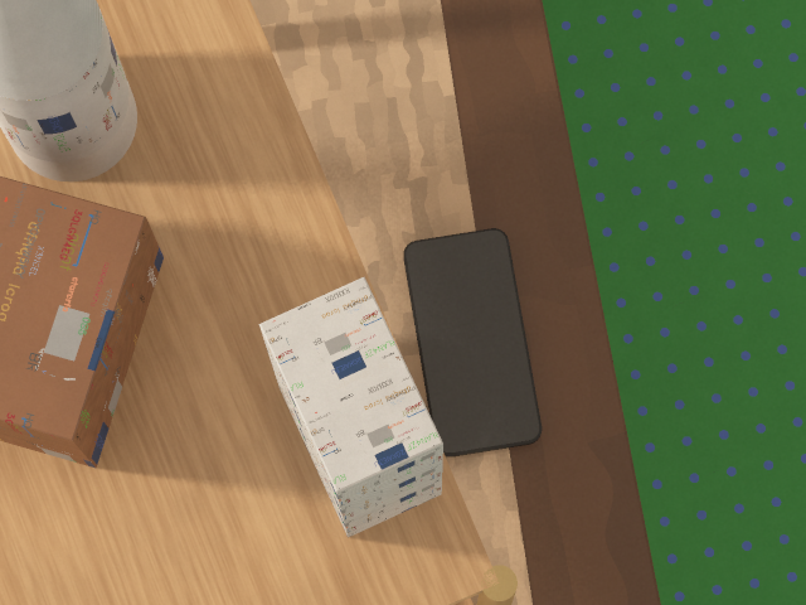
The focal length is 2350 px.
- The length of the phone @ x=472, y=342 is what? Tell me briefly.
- The true length of the phone @ x=472, y=342, not its pixel size, is 15.6 centimeters.
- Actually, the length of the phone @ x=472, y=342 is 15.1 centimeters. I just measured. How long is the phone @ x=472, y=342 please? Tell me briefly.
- Along its longest axis, the phone @ x=472, y=342 measures 15.1 centimeters.
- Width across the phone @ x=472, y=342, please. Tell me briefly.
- The width of the phone @ x=472, y=342 is 7.2 centimeters.
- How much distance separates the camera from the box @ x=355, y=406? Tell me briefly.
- In camera coordinates, the box @ x=355, y=406 has a depth of 111.5 centimeters.
